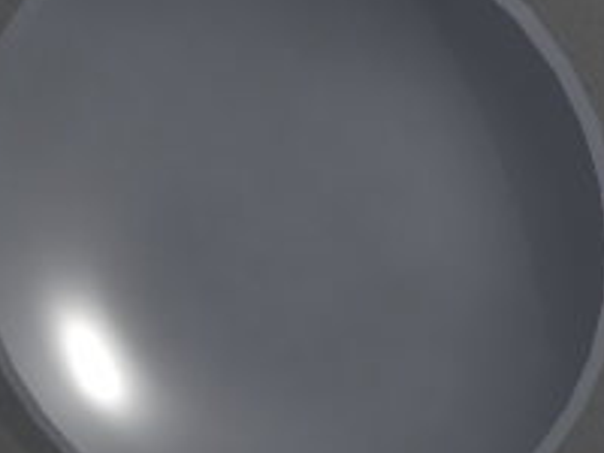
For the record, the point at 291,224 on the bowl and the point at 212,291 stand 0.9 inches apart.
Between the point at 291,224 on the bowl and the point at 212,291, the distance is 0.9 inches.
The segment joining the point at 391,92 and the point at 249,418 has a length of 3 inches.
